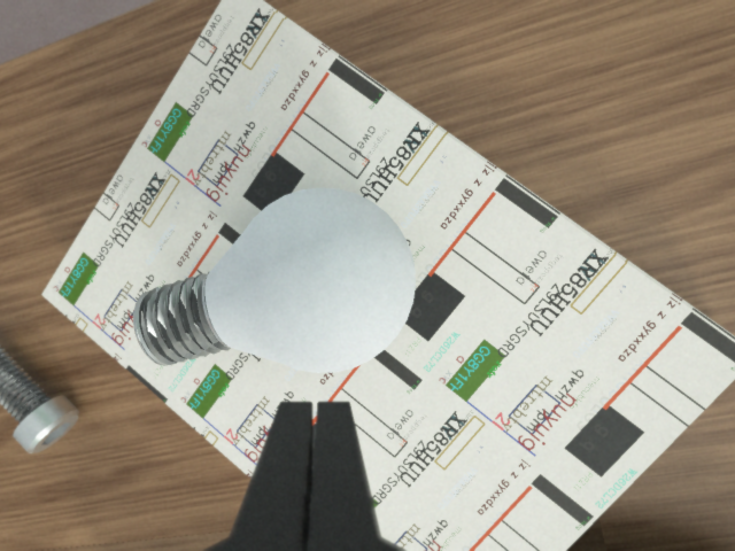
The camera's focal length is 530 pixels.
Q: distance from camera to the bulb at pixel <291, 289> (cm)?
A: 13.1
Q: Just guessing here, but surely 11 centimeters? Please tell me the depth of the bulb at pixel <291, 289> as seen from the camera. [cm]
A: 13.1
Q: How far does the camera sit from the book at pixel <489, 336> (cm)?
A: 17.8
